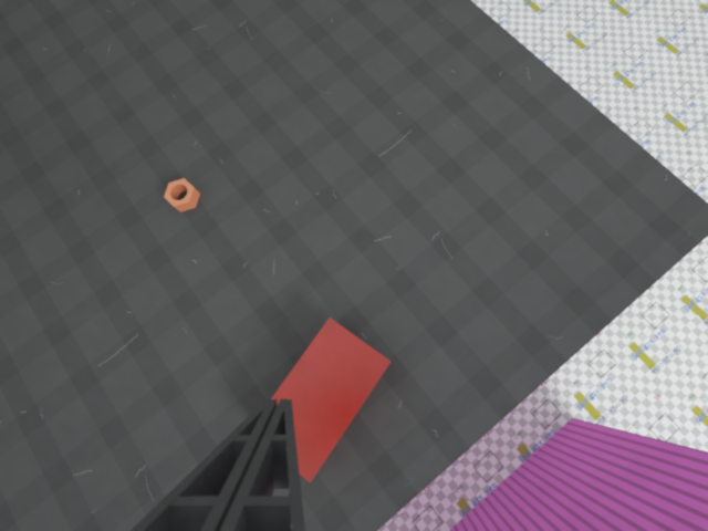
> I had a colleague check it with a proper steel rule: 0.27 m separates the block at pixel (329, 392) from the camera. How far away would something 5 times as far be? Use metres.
That comes to 1.35 m.
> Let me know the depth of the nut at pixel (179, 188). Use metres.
Depth: 0.344 m.
